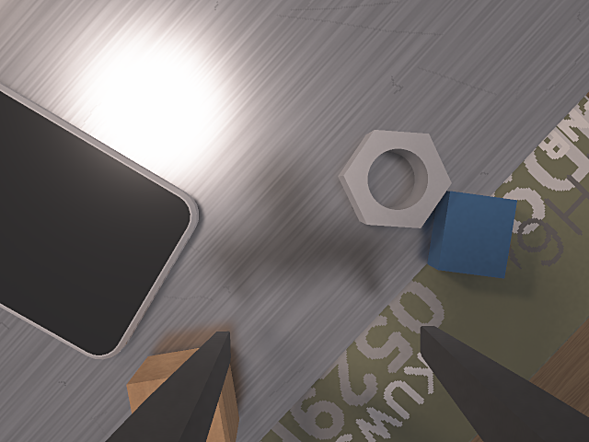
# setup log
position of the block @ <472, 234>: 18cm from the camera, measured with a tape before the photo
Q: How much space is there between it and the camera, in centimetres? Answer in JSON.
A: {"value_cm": 18}
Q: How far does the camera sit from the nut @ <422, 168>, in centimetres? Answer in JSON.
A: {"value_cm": 17.8}
